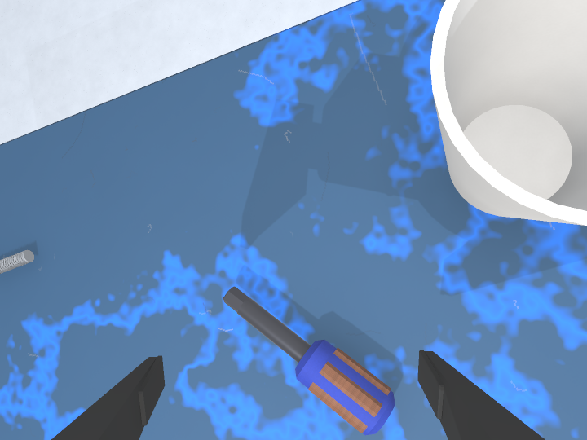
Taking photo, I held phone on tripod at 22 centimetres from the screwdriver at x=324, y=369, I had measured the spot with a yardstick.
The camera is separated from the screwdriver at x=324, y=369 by 22 centimetres.
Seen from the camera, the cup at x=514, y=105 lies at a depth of 22.6 centimetres.
